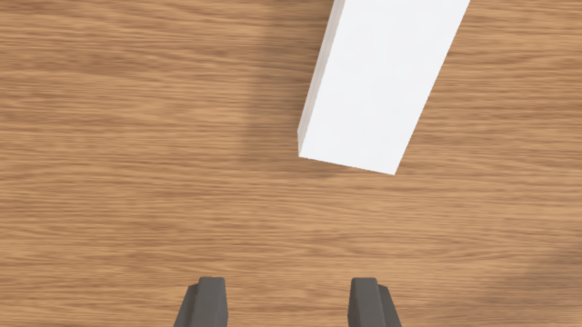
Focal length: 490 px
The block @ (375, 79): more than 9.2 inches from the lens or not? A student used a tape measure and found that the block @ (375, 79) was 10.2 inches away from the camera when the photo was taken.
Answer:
yes
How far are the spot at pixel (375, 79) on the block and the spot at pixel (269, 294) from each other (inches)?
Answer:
I get 8.4 inches.
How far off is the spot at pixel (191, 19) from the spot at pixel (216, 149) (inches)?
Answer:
3.4 inches
